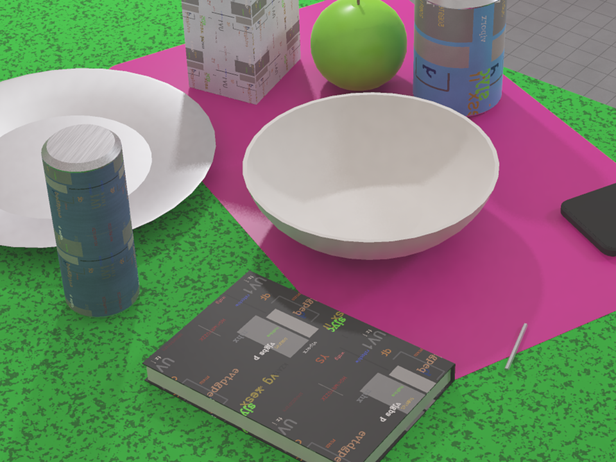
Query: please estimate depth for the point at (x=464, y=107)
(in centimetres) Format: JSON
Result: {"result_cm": 124.4}
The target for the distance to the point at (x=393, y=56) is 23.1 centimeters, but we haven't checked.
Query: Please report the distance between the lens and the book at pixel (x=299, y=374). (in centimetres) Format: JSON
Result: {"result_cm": 99.8}
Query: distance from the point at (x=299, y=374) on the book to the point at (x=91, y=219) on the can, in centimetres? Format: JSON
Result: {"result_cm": 17.2}
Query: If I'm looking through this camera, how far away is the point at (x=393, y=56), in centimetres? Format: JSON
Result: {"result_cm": 125.4}
